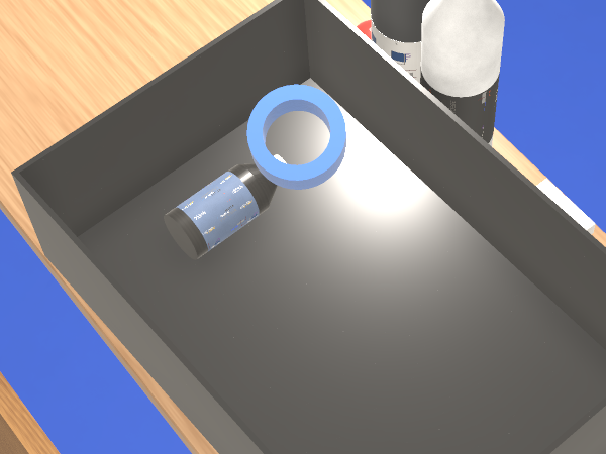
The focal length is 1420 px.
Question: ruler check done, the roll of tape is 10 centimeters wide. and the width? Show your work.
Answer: Real size ≈ 10.0 cm (as stated)
So the width is 10.0 cm.
